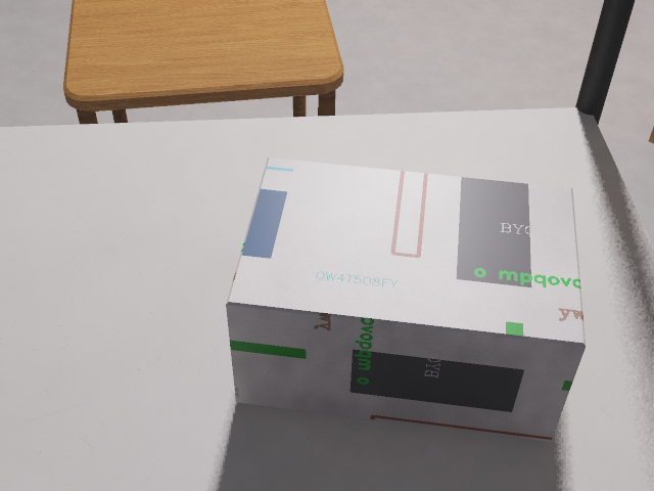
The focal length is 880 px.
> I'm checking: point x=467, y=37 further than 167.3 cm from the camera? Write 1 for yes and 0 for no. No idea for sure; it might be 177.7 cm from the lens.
1
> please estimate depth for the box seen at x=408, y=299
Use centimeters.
29.9 cm
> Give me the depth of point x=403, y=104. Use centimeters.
209.2 cm
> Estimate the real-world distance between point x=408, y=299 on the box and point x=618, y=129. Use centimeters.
187.9 cm
